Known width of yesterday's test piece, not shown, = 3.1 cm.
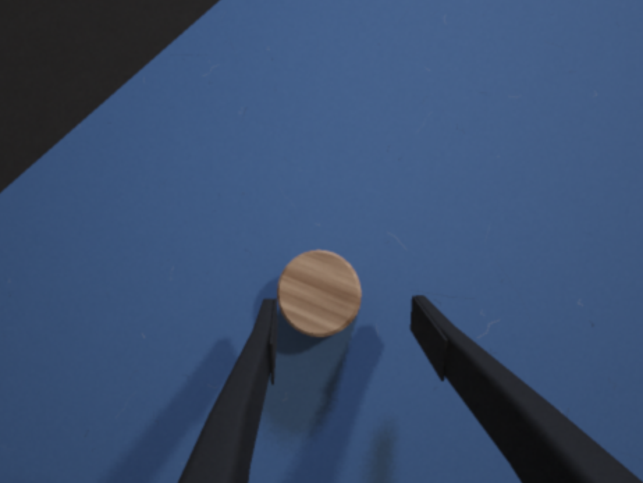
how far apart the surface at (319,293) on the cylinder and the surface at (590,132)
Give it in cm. roughly 16.2 cm
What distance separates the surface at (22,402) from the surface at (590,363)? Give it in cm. About 28.9 cm, straight-line.
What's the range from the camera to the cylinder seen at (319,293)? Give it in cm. Maybe 16.7 cm.
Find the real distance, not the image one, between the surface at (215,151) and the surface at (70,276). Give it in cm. Approximately 11.7 cm.
